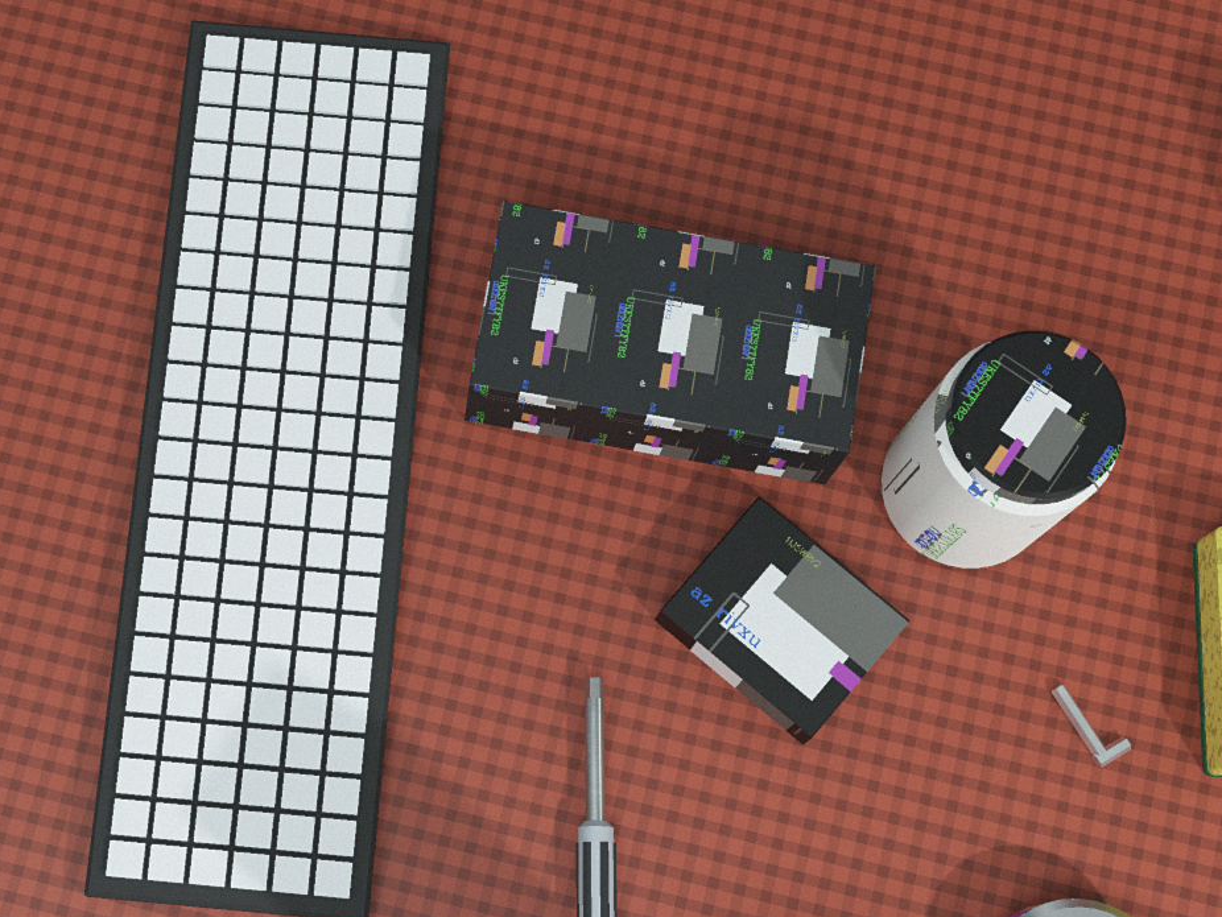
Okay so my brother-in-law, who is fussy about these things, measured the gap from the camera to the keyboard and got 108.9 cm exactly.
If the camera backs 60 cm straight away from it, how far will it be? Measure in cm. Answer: 168.9
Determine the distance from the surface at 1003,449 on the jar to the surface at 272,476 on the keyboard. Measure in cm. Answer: 33.7
